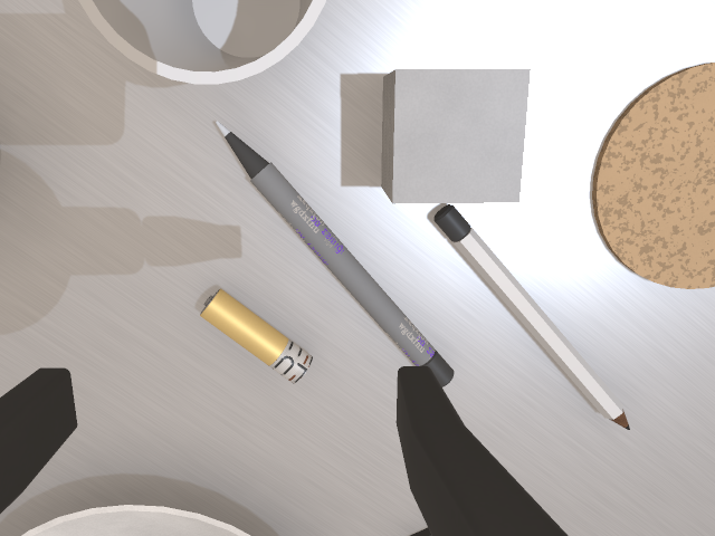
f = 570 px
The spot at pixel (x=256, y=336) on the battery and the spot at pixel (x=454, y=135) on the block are 4.4 inches apart.
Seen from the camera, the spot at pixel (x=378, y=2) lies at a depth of 8.5 inches.
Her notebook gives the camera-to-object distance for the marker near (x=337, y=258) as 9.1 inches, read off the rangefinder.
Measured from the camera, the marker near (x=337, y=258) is 9.1 inches away.
